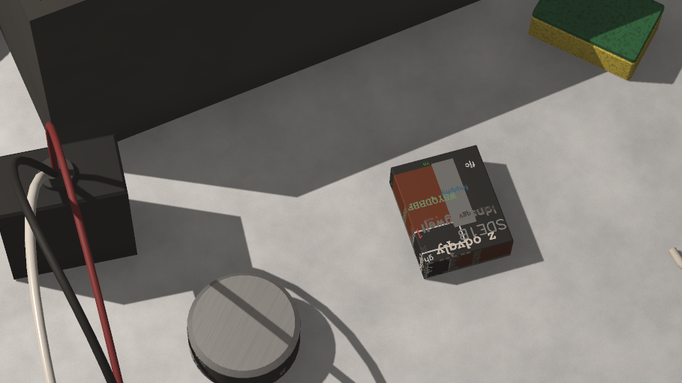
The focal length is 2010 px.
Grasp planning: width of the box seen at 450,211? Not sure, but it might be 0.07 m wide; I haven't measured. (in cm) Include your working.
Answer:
Depth ≈ 155.5 cm
Edges: (405, 227), (495, 195)
Size in pixels = √((495 - 405)² + (227 - 195)²) = 96 px
True size = depth · size in pixels / focal length = 155.5 · 96 / 2010 = 7.4 cm
